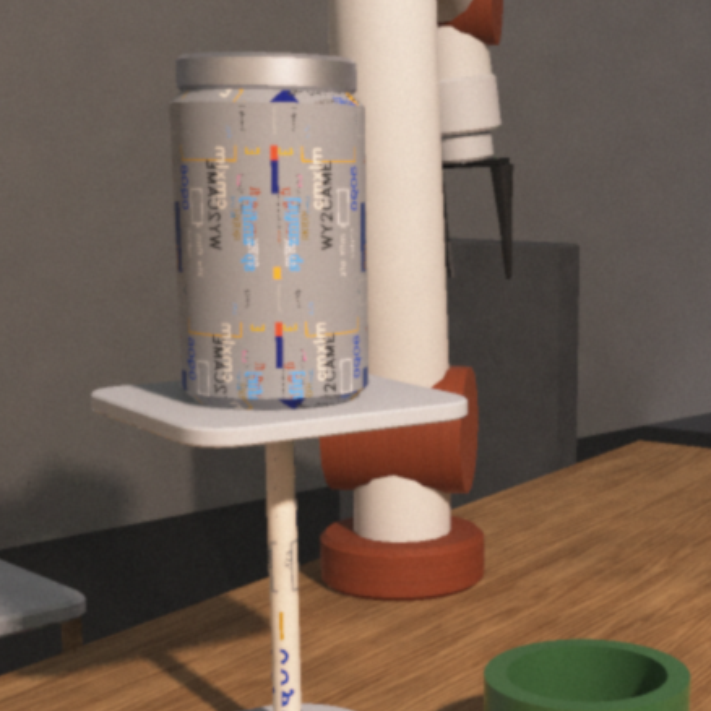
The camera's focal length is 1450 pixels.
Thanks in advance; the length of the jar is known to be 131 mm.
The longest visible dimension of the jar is 131 mm.
